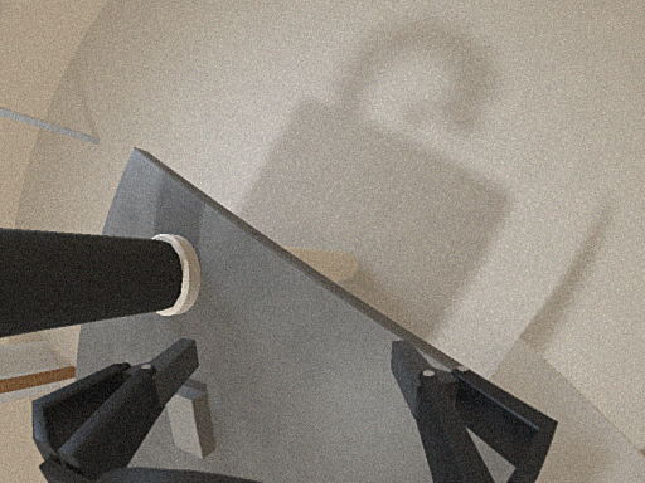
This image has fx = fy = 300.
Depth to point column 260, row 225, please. 109.7 cm
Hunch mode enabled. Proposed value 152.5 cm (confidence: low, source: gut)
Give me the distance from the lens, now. 109.7 cm
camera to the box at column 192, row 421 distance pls 25.8 cm
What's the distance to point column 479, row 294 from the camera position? 82.1 cm
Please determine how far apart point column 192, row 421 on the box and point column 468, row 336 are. 83 cm
